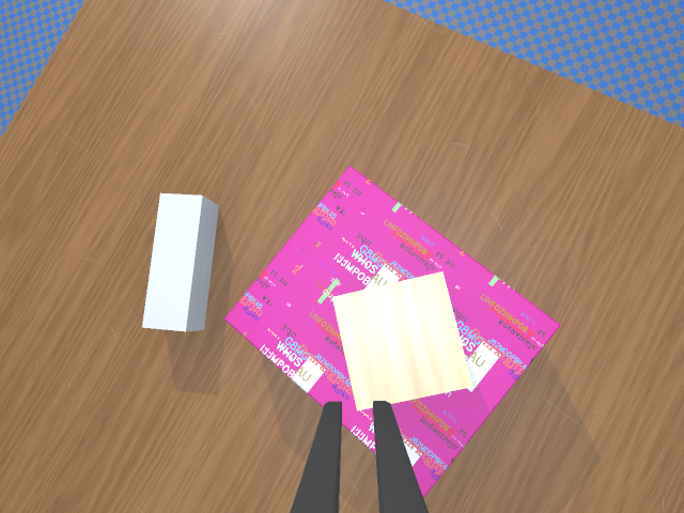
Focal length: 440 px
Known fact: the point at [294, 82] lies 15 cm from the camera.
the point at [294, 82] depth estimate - 15 cm
